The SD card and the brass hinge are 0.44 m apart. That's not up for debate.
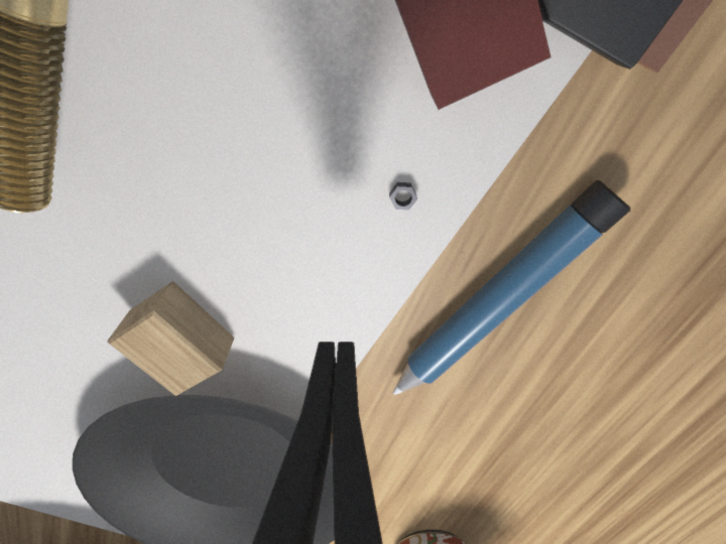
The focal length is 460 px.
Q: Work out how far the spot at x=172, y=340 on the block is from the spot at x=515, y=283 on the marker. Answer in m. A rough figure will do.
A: It comes to 0.15 m.
